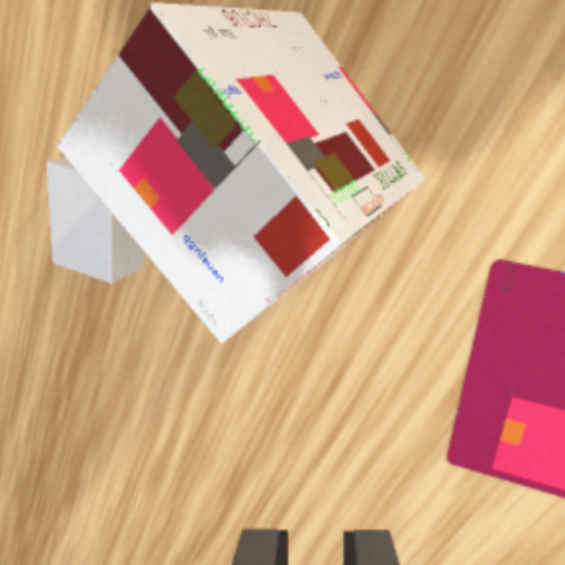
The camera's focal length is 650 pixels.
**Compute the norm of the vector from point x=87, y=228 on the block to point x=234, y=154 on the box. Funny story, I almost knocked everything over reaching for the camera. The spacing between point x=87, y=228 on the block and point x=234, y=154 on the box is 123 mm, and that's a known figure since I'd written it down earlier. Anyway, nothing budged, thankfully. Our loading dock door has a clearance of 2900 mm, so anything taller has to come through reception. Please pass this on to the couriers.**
Based on your figure, 123 mm.

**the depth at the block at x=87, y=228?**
The camera is 259 mm from the block at x=87, y=228.

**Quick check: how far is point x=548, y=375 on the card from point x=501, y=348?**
19 mm

